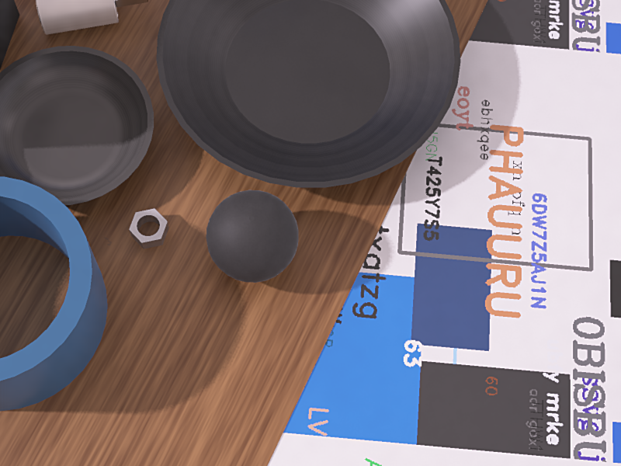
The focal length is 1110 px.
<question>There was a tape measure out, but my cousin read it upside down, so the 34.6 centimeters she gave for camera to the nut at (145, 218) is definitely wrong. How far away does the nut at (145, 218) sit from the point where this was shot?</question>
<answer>Around 53.6 centimeters.</answer>
